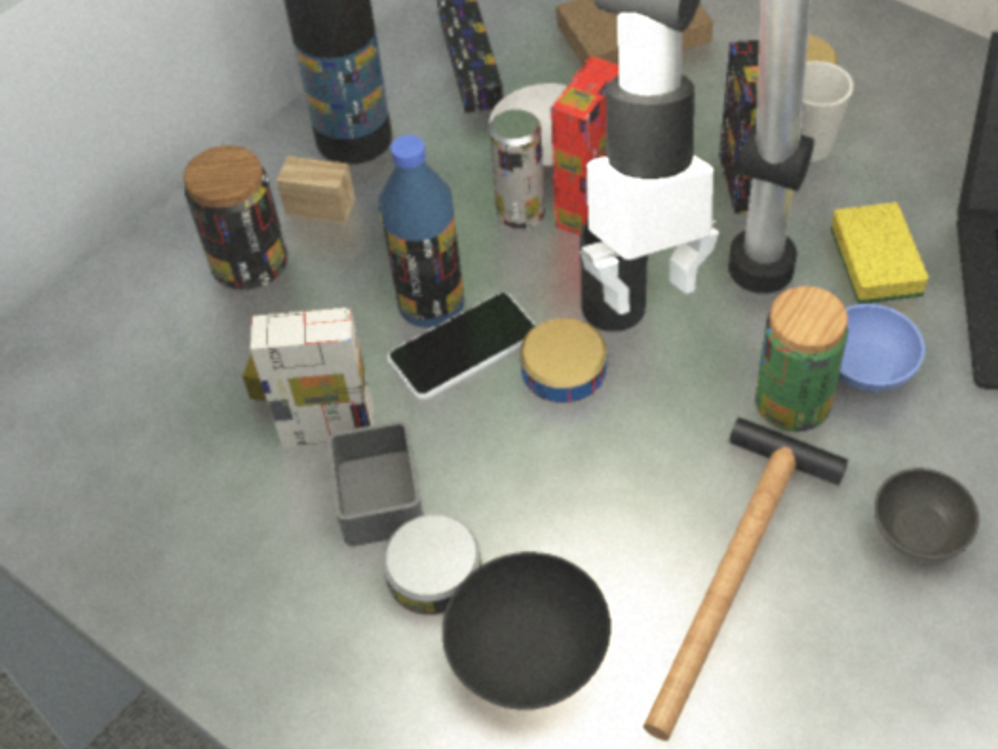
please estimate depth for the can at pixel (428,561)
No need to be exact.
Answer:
About 46 inches
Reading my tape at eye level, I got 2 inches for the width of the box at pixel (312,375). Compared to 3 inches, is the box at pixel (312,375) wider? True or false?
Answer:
False
